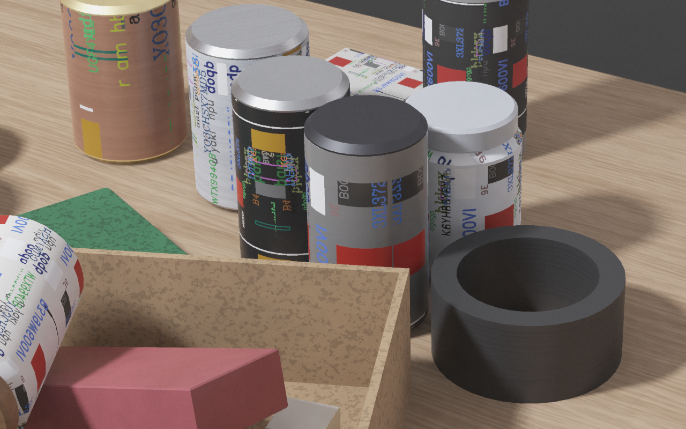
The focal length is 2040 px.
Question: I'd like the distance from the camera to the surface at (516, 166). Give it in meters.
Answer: 1.144 m

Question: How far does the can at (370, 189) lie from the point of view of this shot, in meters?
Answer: 1.066 m

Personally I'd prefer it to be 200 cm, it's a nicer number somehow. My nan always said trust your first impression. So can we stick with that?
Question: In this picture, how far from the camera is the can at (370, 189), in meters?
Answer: 1.066 m

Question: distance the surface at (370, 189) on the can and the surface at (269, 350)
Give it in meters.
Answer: 0.128 m

